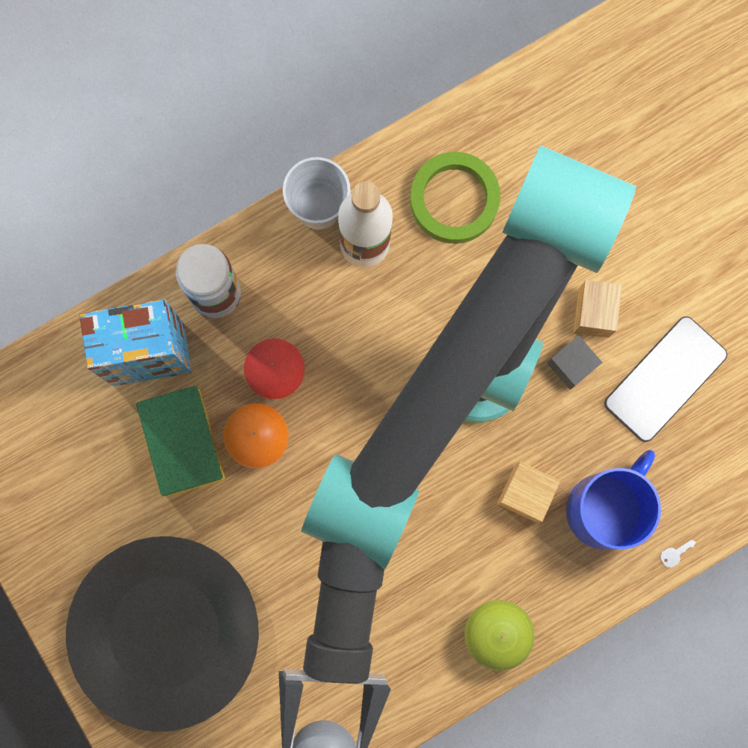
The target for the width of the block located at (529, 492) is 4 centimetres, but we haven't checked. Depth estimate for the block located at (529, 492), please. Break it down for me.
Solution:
Real span ≈ 5.4 cm
Edges: (507, 482), (551, 502)
Span in the image = √((551 - 507)² + (502 - 482)²) = 48 px
Focal length ≈ 1430 px
Depth = focal length × real span / span in the image = 1430 × 5.4 / 48 = 160.9 cm
